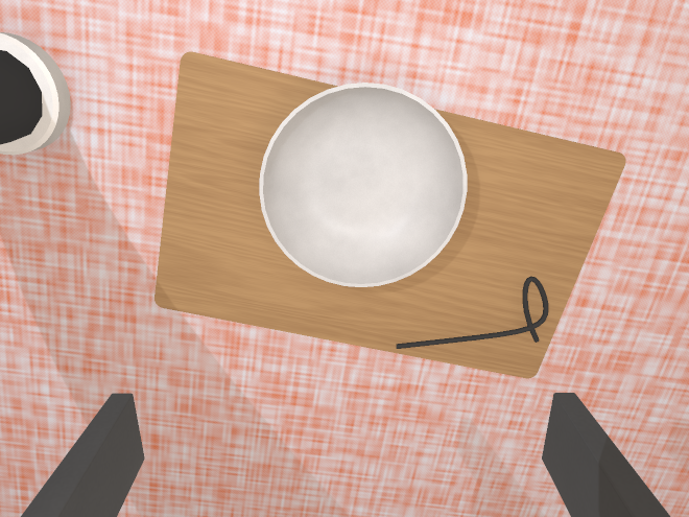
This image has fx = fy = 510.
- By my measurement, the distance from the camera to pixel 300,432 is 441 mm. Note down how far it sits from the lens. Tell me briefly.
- That's 441 mm.
